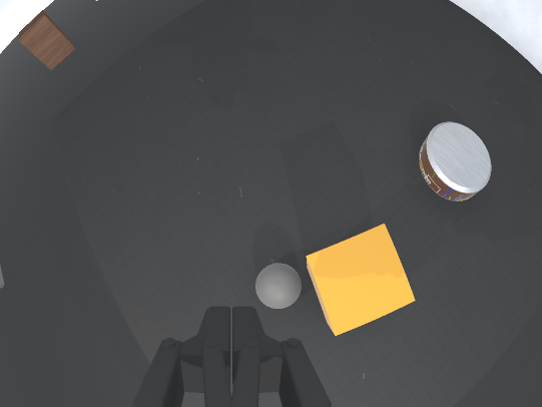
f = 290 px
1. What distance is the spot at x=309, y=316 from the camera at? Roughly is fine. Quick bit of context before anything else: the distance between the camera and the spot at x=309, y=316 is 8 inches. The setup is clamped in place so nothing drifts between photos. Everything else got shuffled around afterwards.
The camera is 8 inches from the spot at x=309, y=316.
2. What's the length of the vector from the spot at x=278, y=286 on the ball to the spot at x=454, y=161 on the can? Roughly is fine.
I get 7 inches.
